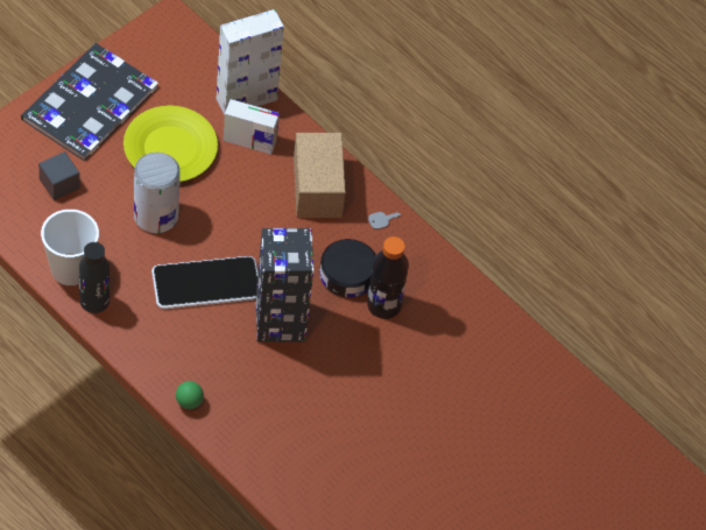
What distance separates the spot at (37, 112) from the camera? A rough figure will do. approx. 13 feet
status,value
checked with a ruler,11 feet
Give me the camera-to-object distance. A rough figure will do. 11 feet
